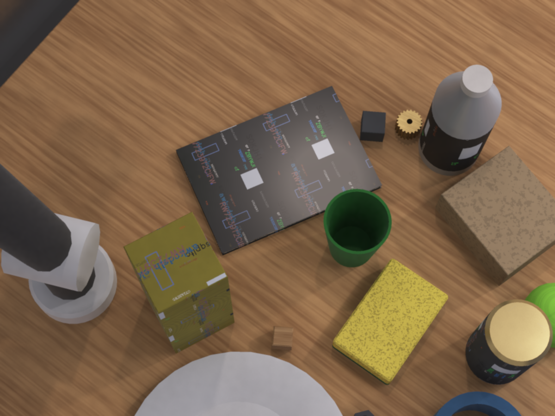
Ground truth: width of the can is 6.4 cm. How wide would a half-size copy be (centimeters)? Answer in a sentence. That would be 3.2 cm.
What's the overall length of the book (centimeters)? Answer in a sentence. It's 19.5 cm long.
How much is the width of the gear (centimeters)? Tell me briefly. 2.8 cm wide.
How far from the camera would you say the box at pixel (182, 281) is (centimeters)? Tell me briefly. 100.6 cm from the camera.
